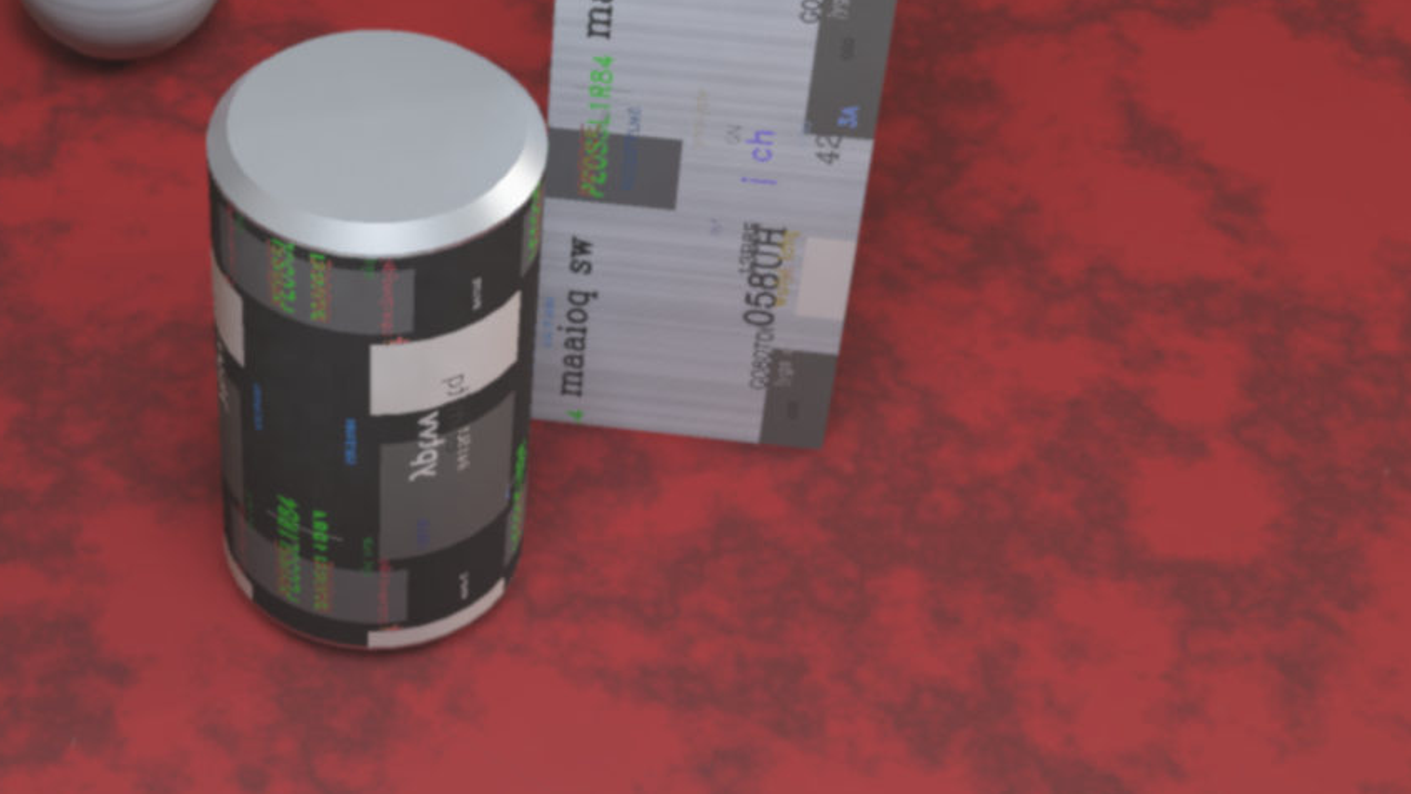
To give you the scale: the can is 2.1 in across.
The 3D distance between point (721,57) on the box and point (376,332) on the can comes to 3.3 in.
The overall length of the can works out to 4.4 in.
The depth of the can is 18.3 in.
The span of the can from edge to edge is 2.1 in.
